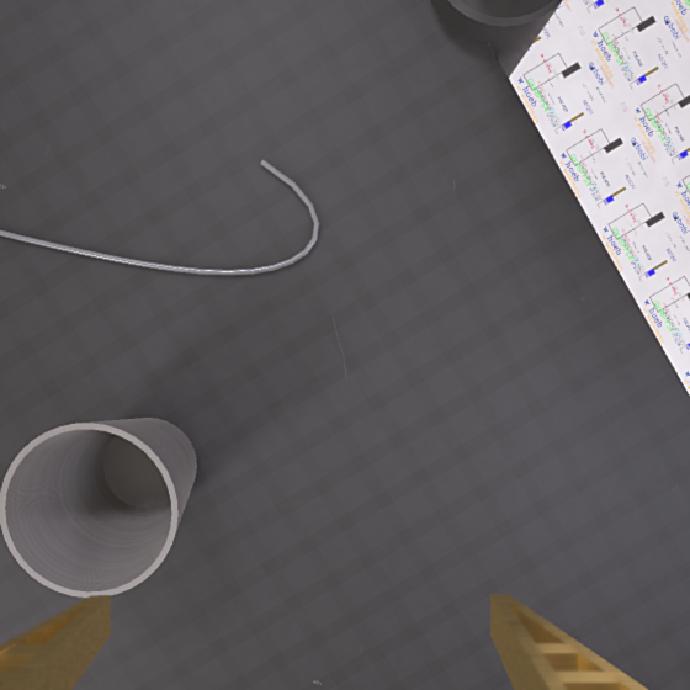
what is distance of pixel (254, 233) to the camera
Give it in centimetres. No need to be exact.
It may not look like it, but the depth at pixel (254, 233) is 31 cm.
31 cm

